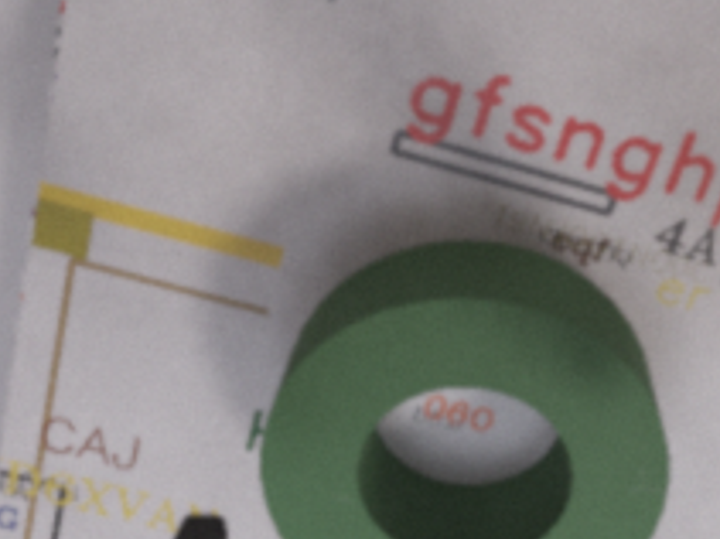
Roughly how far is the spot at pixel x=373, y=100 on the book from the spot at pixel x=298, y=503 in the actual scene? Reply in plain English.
The straight-line distance between the spot at pixel x=373, y=100 on the book and the spot at pixel x=298, y=503 is 6.1 cm.
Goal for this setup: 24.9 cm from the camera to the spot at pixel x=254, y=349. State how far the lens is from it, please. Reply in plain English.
The spot at pixel x=254, y=349 has a depth from the camera of 16.7 cm.
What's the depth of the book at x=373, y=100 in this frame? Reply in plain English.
The z-distance from the camera to the book at x=373, y=100 is 14.5 cm.
